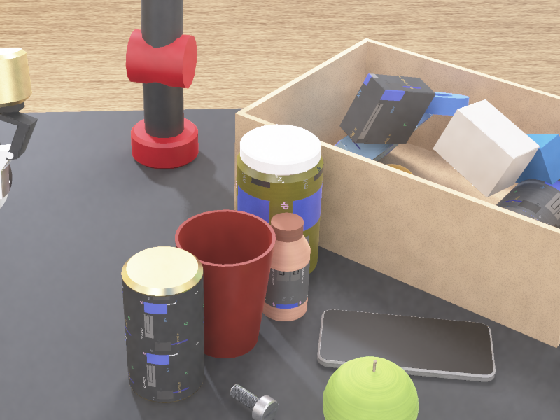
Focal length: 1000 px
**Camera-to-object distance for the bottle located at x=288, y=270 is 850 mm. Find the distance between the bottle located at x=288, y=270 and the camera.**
850 mm.

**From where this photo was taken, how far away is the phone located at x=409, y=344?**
847 mm.

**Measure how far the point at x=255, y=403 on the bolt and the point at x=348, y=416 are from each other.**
86 mm.

